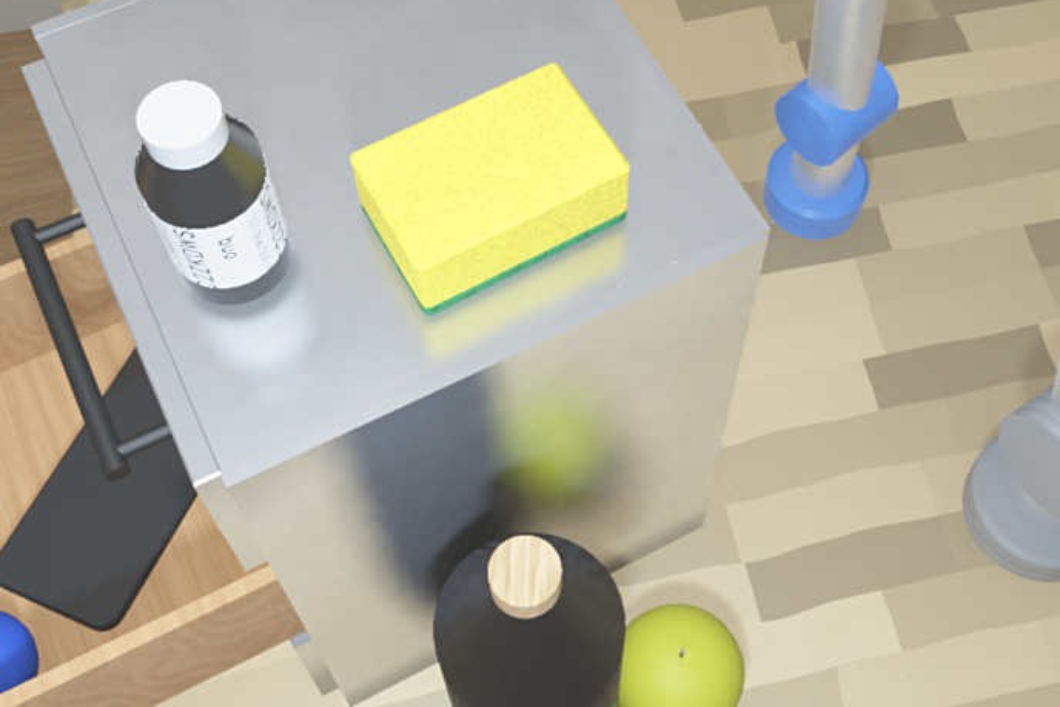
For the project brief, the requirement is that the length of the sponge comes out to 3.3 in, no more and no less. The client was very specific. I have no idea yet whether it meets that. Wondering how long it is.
4 in
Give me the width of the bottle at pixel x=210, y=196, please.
1.8 in
